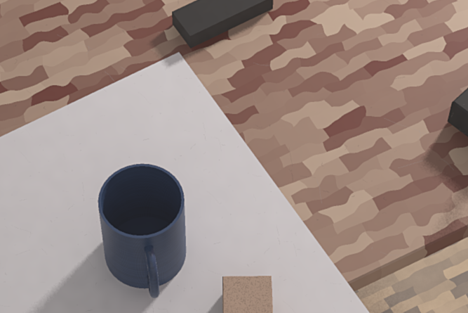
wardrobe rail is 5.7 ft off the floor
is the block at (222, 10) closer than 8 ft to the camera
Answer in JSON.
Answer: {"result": true}
